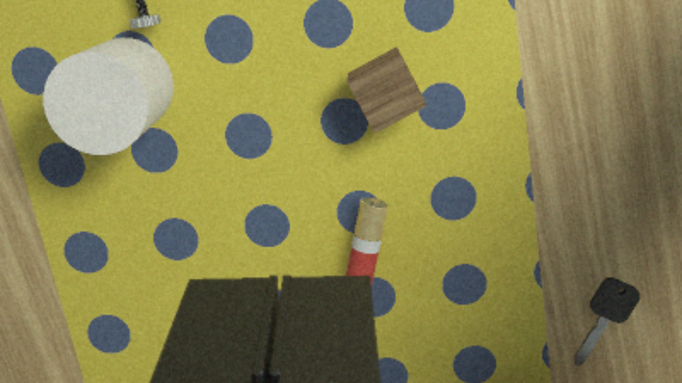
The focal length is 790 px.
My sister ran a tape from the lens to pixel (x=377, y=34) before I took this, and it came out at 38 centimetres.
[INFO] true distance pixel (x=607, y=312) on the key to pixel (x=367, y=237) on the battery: 13.6 centimetres
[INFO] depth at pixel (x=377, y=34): 38 centimetres
